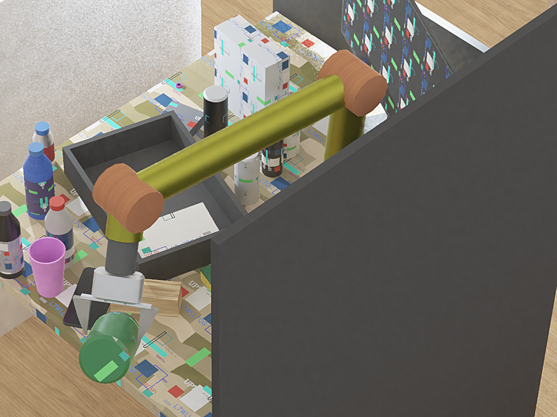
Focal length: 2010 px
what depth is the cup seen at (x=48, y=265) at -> The cup seen at (x=48, y=265) sits about 3.95 meters away.
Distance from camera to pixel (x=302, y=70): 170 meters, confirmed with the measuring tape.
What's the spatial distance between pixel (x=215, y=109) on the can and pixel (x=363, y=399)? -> ~0.71 meters
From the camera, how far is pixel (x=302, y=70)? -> Roughly 4.54 meters. The 170 meters figure must have the wrong number or unit.
